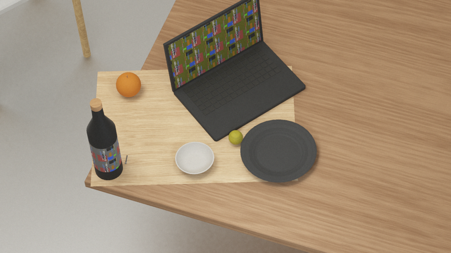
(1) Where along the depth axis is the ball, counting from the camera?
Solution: Approximately 10.9 feet.
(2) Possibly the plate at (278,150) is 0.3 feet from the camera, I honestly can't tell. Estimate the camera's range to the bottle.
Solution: Approximately 10.4 feet.
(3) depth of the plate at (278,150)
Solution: Approximately 11 feet.
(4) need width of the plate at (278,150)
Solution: Approximately 0.7 feet.
